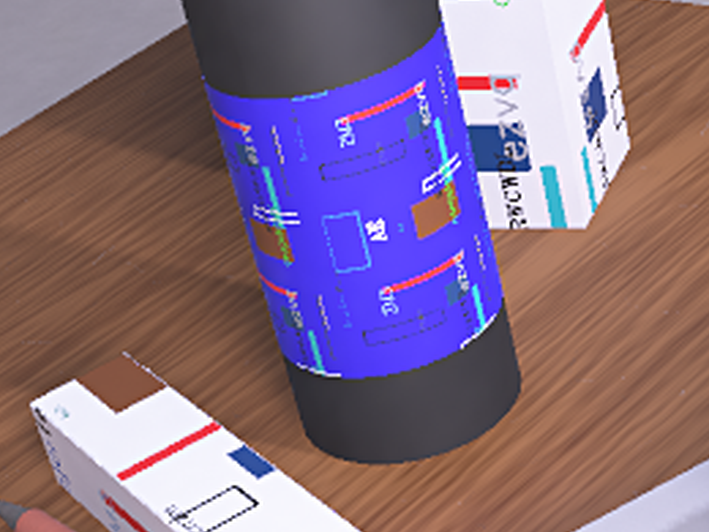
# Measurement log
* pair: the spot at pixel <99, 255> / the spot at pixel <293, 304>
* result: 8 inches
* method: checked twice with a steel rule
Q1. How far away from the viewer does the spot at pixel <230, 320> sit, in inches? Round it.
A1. 30 inches

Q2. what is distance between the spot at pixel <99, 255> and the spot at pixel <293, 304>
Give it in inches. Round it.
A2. 8 inches

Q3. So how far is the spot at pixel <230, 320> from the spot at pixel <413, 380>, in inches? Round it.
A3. 5 inches

